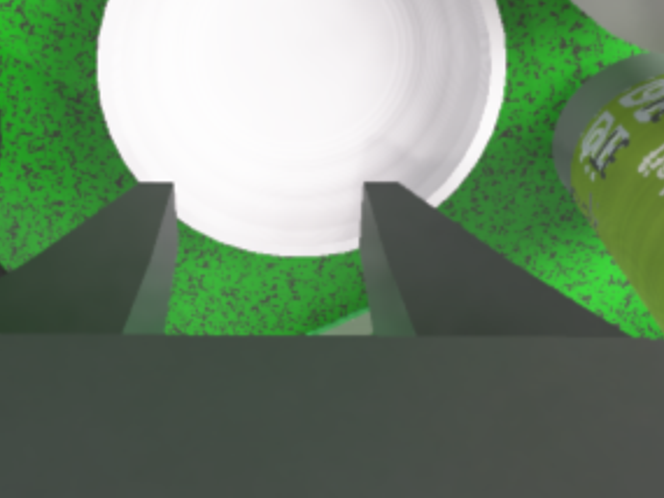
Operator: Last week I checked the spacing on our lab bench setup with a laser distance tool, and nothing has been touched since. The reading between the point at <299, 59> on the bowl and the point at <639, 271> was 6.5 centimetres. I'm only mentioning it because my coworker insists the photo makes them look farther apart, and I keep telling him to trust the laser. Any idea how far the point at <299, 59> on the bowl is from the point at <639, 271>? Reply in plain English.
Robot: 6.5 centimetres, going by the figure you gave.
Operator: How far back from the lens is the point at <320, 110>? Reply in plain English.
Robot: That's 13.9 centimetres.
